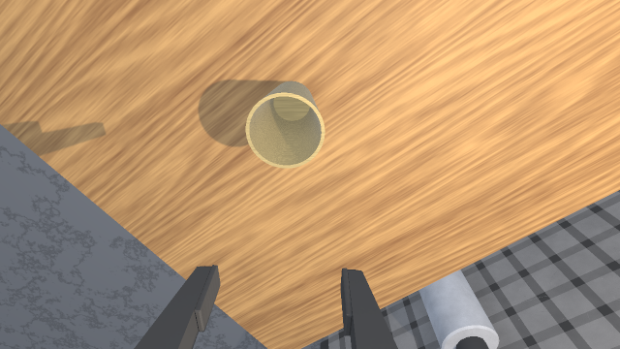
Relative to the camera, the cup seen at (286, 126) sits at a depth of 370 mm.
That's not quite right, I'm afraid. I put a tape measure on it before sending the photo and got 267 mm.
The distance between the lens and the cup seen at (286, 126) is 267 mm.
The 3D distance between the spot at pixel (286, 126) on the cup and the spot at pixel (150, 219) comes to 170 mm.
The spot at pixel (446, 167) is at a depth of 299 mm.
